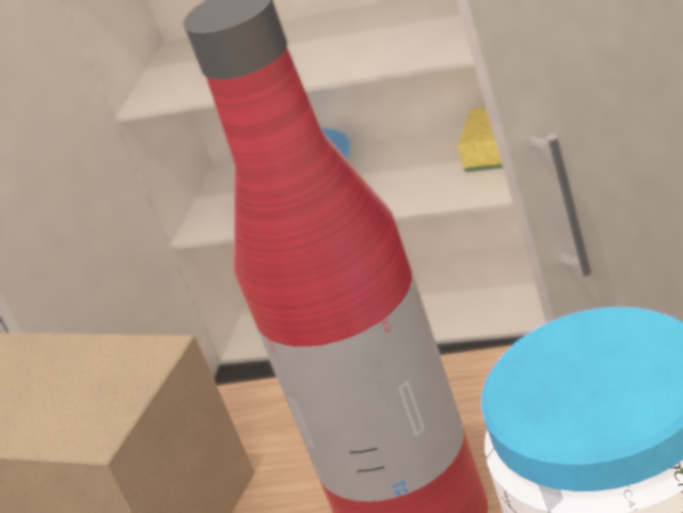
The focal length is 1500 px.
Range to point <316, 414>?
about 540 mm
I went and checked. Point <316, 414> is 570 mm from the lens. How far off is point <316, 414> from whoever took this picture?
570 mm
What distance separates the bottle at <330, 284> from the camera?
about 532 mm
